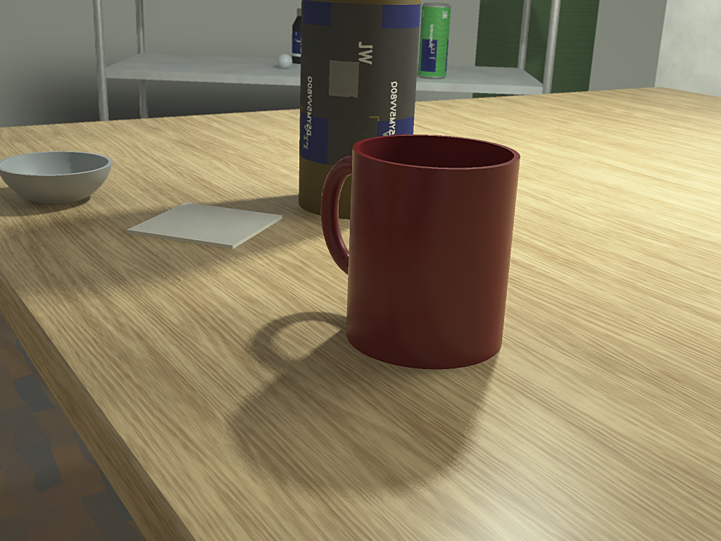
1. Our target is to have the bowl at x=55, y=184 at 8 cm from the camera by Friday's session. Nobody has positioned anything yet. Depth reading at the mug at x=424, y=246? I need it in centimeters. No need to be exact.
41 cm.
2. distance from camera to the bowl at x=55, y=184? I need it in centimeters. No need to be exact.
65 cm.
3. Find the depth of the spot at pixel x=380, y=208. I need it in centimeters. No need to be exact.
41 cm.
